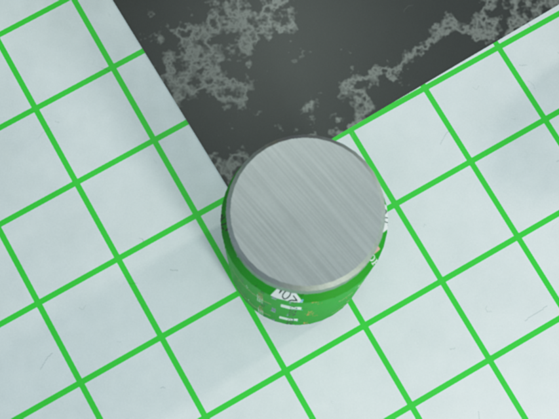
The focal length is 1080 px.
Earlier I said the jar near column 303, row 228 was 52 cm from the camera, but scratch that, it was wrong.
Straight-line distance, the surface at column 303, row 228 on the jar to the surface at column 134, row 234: 17 cm.
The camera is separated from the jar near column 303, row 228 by 47 cm.
